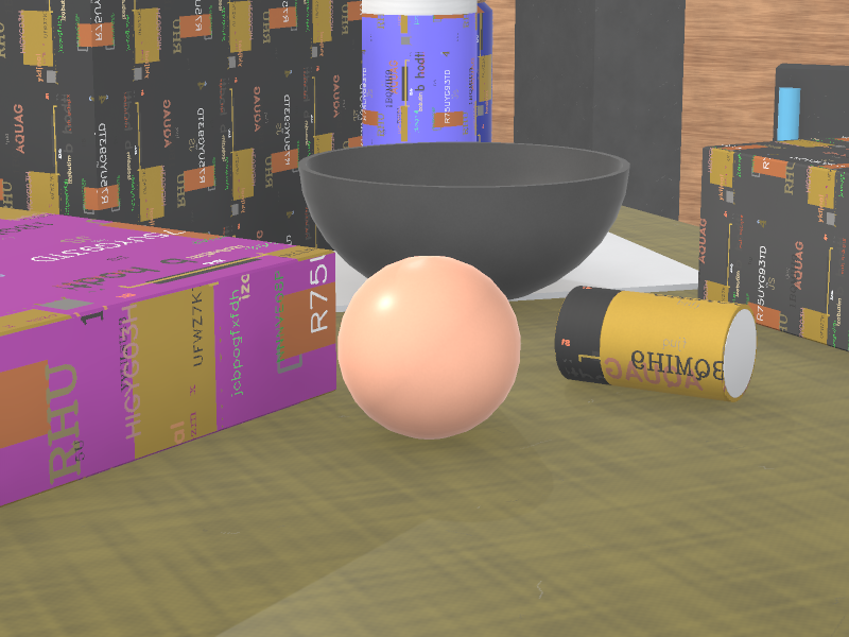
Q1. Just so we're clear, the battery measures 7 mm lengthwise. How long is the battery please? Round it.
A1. I think there's been a mix-up: it looks like 7 cm, not 7 mm.

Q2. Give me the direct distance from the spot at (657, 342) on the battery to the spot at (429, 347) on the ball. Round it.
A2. 10 cm

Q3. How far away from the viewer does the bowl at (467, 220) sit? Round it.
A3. 73 cm

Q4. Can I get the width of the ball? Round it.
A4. 6 cm

